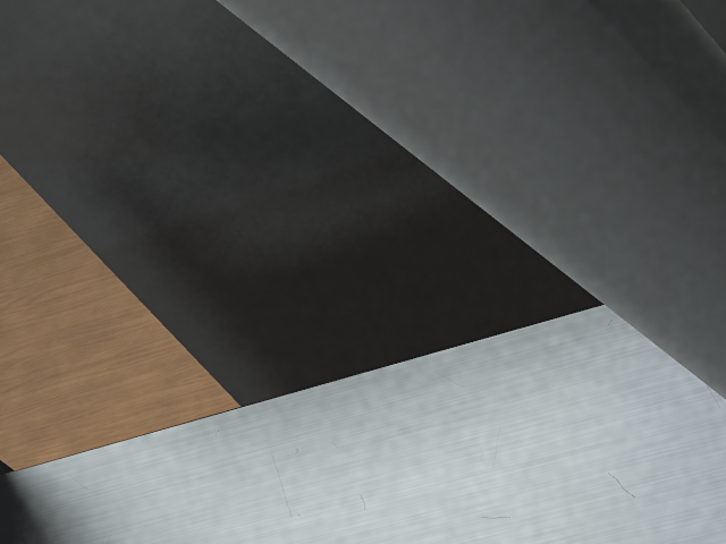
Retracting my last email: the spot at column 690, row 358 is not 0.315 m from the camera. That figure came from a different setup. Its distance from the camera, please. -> Roughly 0.348 m
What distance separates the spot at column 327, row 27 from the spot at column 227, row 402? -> Roughly 1.59 m
